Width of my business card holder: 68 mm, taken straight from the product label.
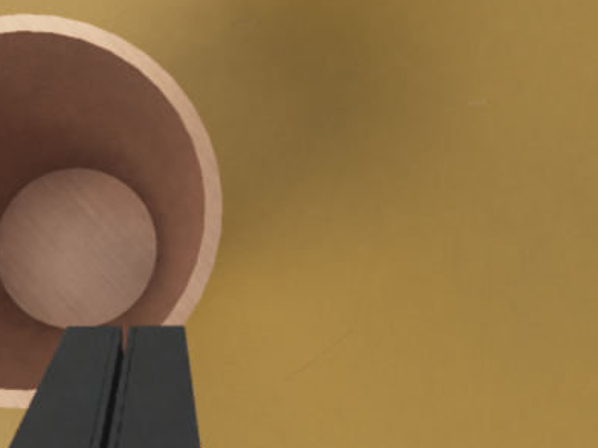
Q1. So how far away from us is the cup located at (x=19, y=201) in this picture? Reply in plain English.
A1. Somewhere near 288 mm.

